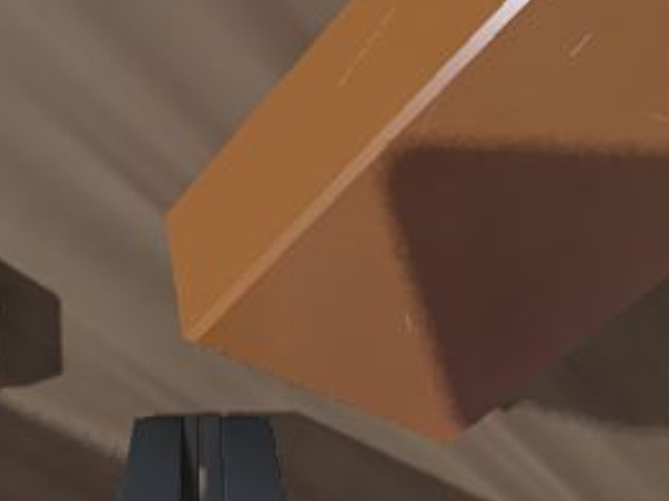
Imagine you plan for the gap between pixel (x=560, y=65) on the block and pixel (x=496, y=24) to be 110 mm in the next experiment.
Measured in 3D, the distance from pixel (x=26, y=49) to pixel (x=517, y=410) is 97 mm.
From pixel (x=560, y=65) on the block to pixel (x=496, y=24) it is 7 mm.
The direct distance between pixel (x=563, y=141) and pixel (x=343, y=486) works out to 86 mm.
